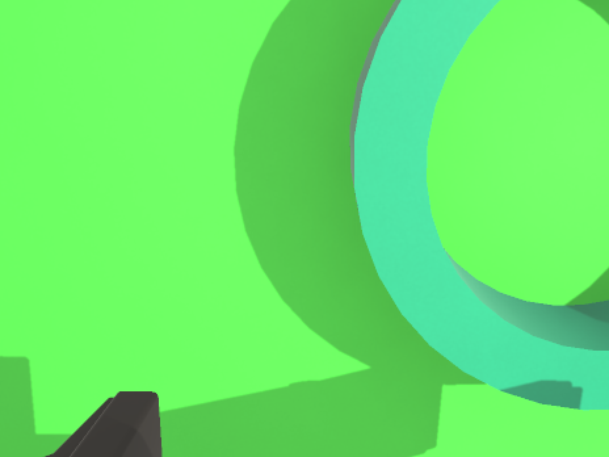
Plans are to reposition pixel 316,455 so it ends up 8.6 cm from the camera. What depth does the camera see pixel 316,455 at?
approx. 15.5 cm
